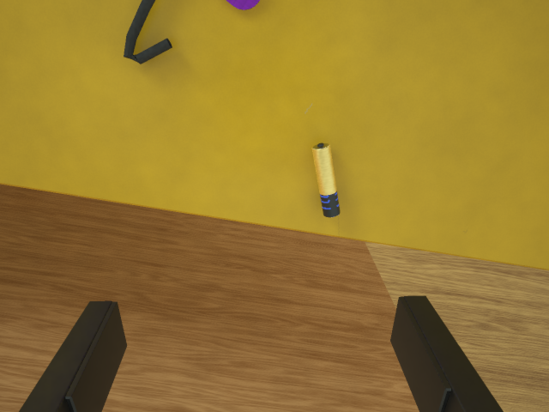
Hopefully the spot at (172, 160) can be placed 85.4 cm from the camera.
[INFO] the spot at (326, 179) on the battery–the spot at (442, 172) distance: 7.2 cm
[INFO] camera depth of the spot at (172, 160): 22.7 cm
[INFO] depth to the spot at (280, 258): 75.7 cm
